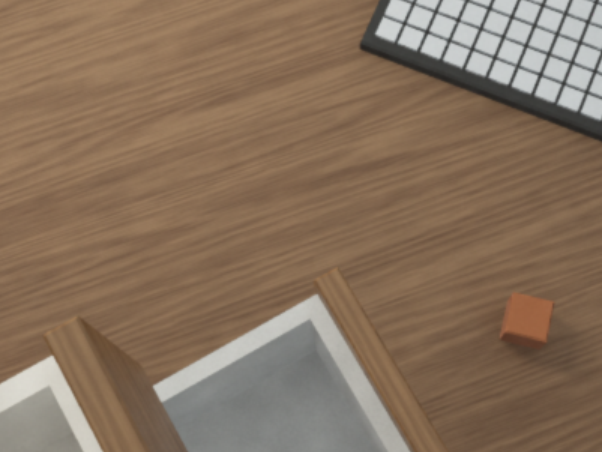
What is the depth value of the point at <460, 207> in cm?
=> 74.1
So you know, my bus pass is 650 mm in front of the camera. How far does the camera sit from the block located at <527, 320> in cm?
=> 68
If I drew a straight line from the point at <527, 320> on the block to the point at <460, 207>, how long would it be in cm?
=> 10.9
